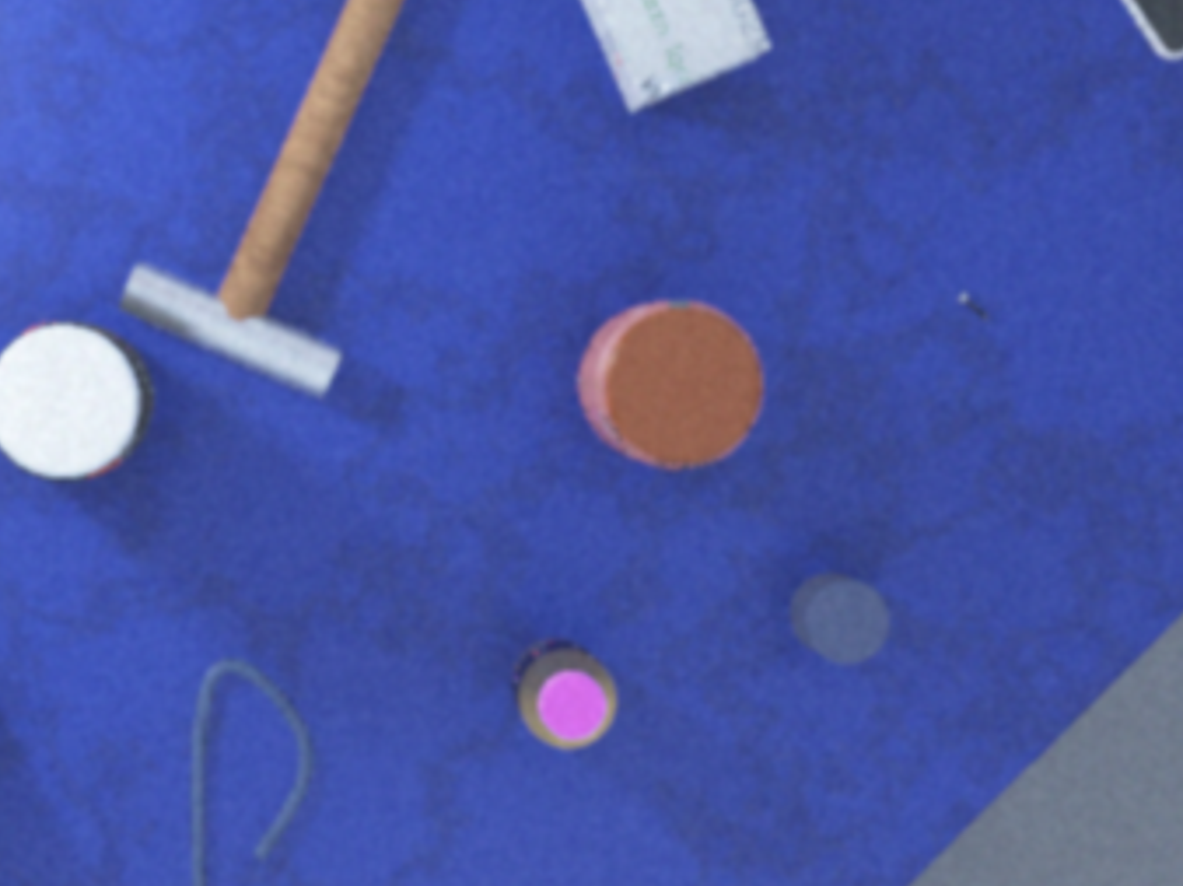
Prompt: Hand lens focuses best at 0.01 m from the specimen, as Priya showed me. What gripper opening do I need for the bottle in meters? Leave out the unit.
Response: 0.04

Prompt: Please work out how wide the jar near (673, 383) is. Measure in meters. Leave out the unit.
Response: 0.08

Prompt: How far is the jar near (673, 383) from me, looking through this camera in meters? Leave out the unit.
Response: 1.77

